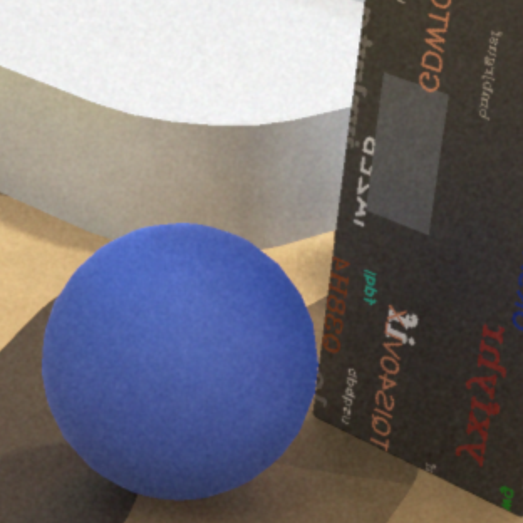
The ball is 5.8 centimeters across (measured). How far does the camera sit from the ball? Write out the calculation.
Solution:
True size ≈ 5.8 cm (given)
Opposite edges: (42, 361), (317, 361)
Size in pixels = 317 - 42 = 275 px
Focal length ≈ 2160 px
Distance from the camera = focal length * true size / size in pixels = 2160 * 5.8 / 275 = 45.6 cm
